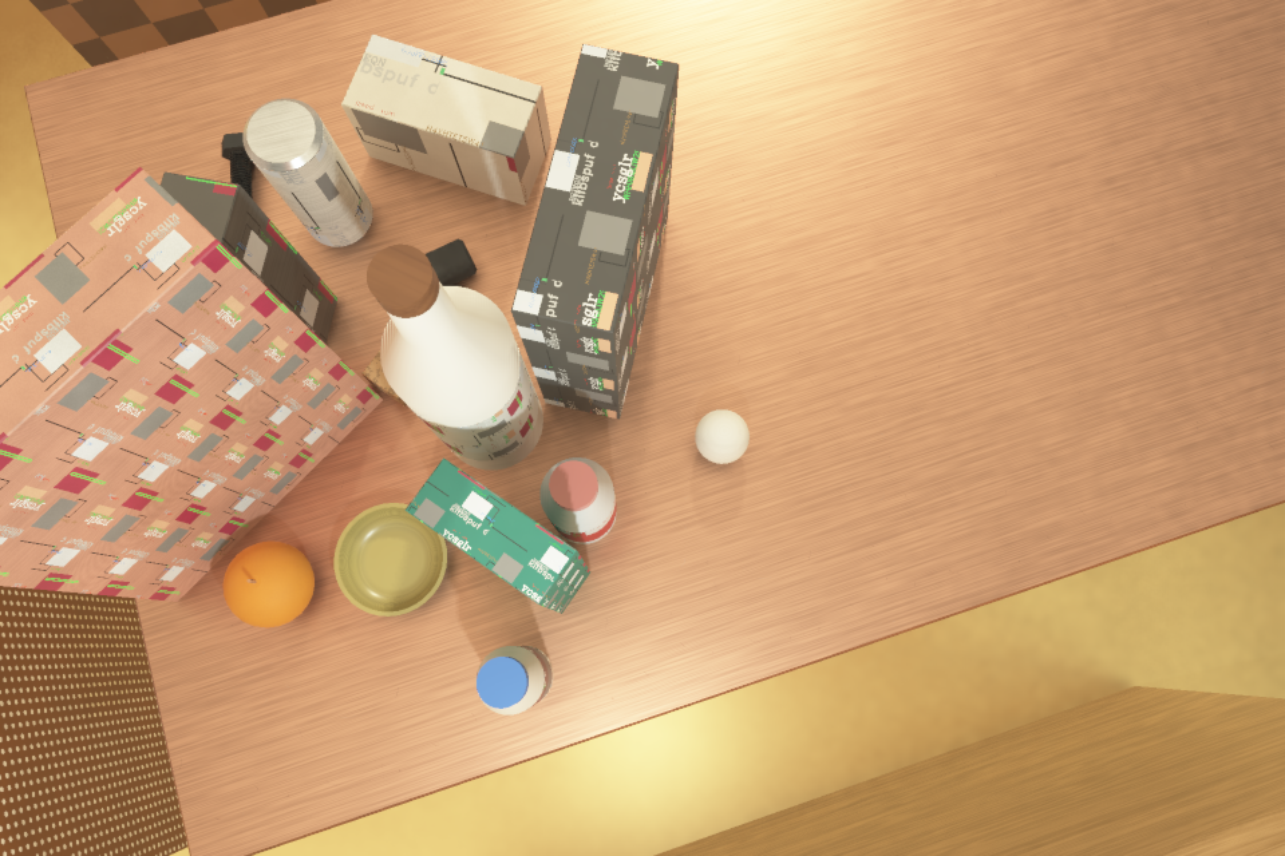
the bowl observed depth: 71.6 centimetres
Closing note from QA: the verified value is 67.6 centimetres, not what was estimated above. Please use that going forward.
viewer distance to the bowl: 67.6 centimetres
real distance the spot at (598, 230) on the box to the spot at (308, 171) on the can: 22 centimetres
